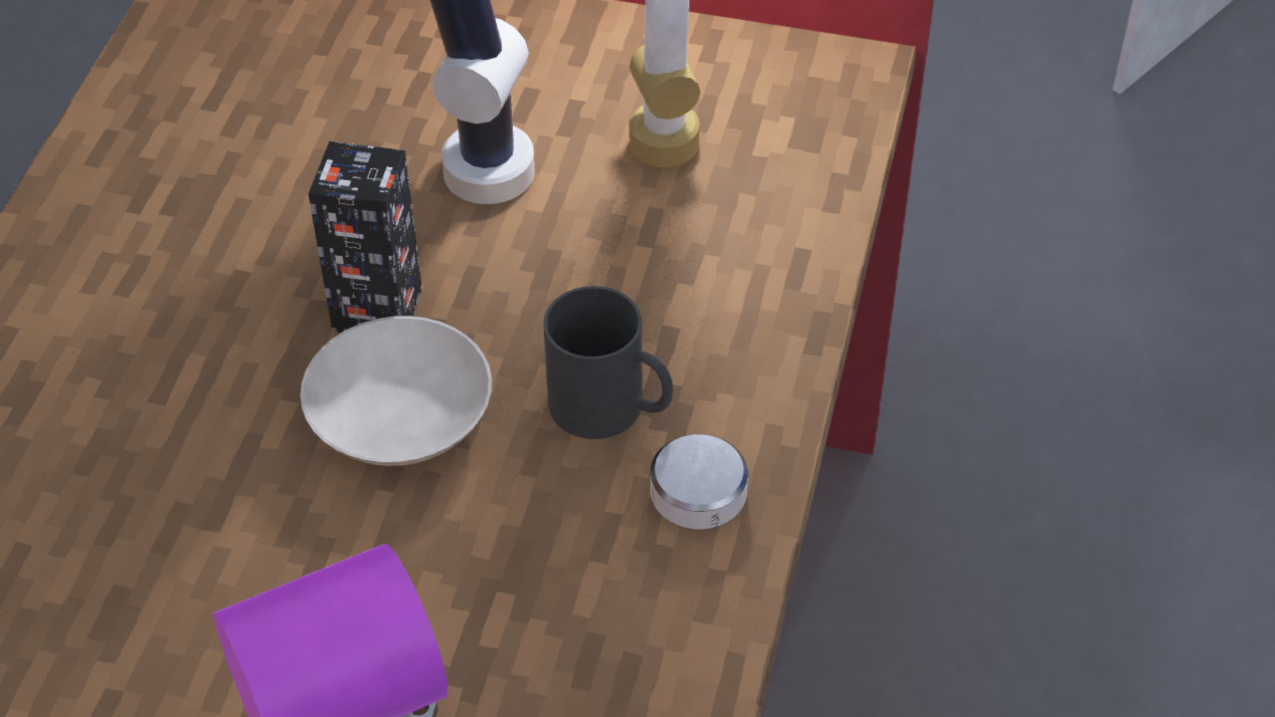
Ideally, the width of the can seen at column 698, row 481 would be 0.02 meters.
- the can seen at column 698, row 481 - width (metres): 0.08
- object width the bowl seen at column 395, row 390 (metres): 0.17
